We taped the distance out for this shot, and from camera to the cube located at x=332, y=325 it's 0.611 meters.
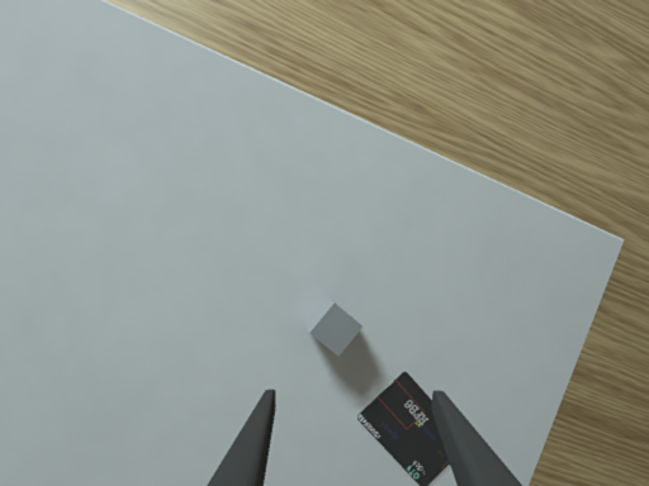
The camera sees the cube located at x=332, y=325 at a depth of 0.611 meters.
